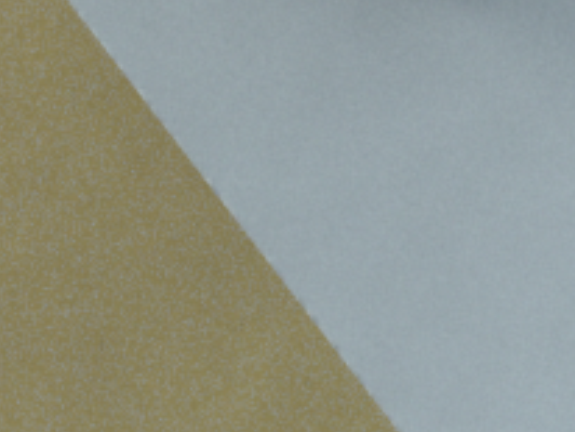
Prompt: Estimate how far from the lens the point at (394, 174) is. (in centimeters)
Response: 44.7 centimetres

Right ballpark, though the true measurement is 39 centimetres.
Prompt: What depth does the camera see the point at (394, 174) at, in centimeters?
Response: 39 centimetres

